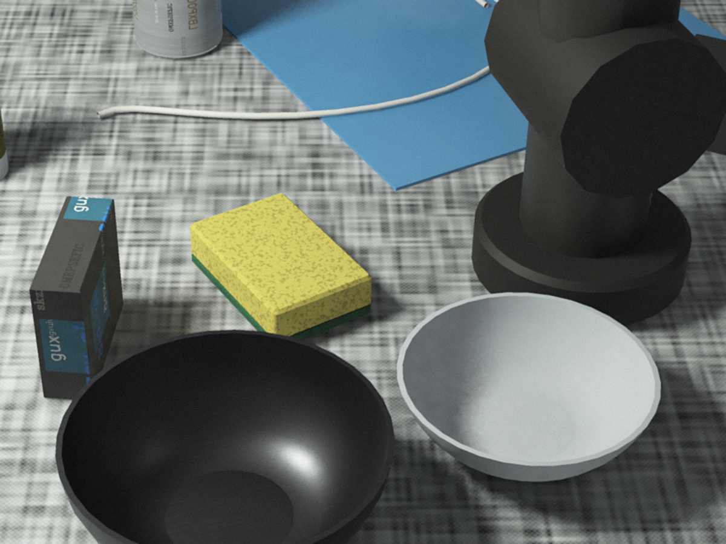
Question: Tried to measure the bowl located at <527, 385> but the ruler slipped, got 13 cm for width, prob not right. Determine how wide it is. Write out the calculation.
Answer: Distance from the camera ≈ 84.1 cm
Endpoints: (398, 382), (660, 391)
Size in pixels = √((660 − 398)² + (391 − 382)²) = 262 px
Focal length ≈ 1590 px
True size = distance from the camera × size in pixels / focal length = 84.1 × 262 / 1590 = 13.9 cm
